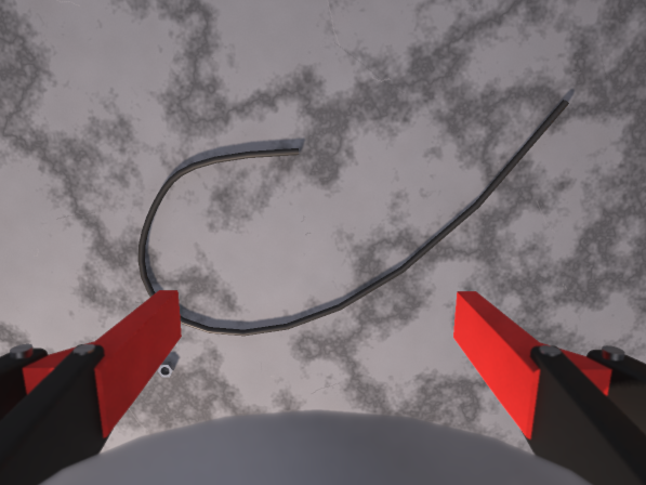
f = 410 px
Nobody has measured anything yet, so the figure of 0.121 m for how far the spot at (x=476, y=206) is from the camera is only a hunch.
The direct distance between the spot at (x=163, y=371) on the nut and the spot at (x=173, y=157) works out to 0.155 m.
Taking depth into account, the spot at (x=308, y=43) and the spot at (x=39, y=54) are 0.172 m apart.
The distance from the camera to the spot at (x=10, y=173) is 0.275 m.
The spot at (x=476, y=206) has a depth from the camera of 0.273 m.
